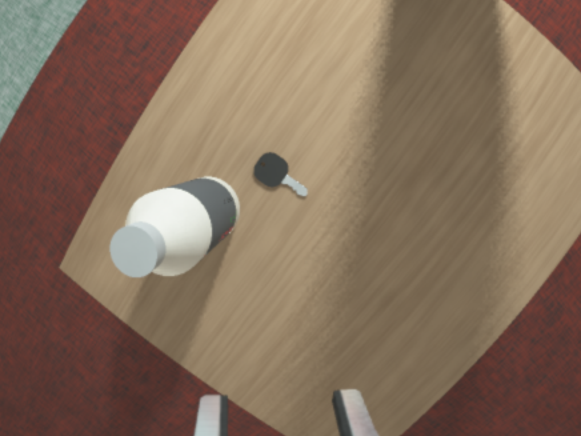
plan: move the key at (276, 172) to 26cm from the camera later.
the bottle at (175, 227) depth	25cm.
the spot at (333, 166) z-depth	36cm.
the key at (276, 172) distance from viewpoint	36cm.
